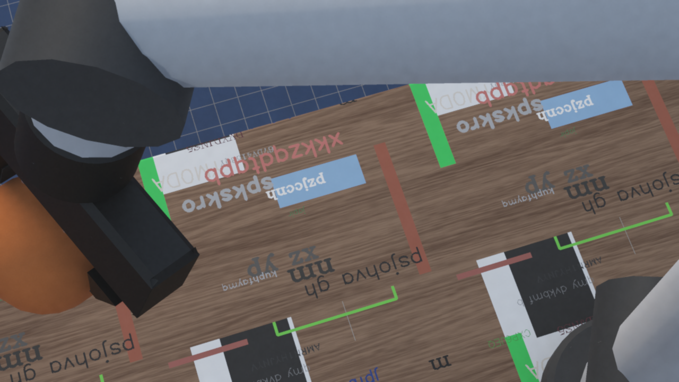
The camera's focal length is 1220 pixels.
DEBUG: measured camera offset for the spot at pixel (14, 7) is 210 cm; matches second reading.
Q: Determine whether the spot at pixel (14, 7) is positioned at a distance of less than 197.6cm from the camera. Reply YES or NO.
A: NO
